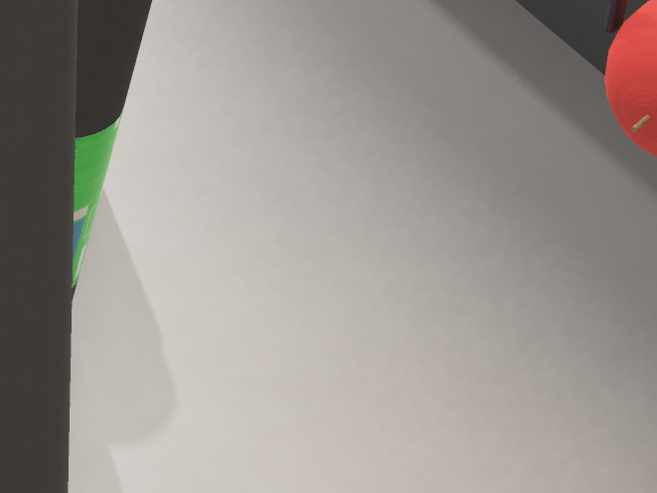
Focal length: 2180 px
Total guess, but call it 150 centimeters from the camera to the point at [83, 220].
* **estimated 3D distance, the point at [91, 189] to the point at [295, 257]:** 22 centimeters.
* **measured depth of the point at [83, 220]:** 114 centimeters.
